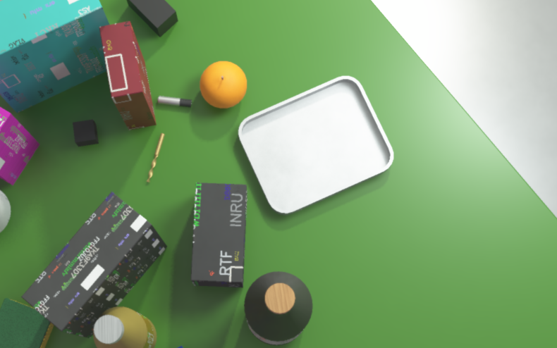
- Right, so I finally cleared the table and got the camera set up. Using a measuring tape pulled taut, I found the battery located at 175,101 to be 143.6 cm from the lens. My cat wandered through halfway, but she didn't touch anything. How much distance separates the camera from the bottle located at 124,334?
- 119 cm
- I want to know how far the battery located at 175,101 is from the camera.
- 143.6 cm
